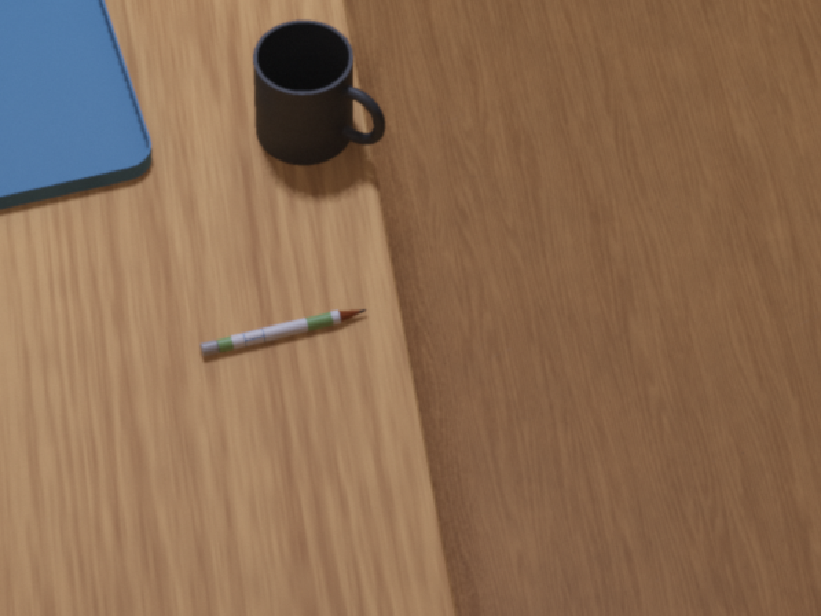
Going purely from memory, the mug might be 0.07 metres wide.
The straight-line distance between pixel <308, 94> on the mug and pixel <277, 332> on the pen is 0.19 metres.
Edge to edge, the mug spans 0.09 metres.
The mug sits 2.45 metres from the camera.
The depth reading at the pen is 2.4 metres.
